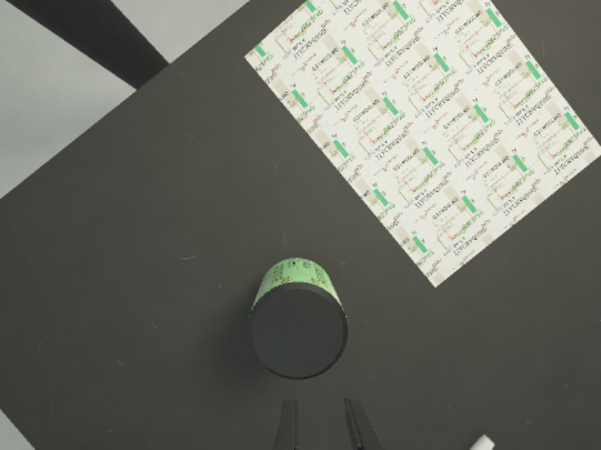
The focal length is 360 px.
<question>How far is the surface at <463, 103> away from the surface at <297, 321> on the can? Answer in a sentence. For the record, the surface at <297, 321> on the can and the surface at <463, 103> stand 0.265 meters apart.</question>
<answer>In the real scene, the surface at <297, 321> on the can and the surface at <463, 103> are separated by 0.265 meters, point to point.</answer>
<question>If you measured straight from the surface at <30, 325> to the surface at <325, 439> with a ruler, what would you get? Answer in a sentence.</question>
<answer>Between the surface at <30, 325> and the surface at <325, 439>, the distance is 0.333 meters.</answer>
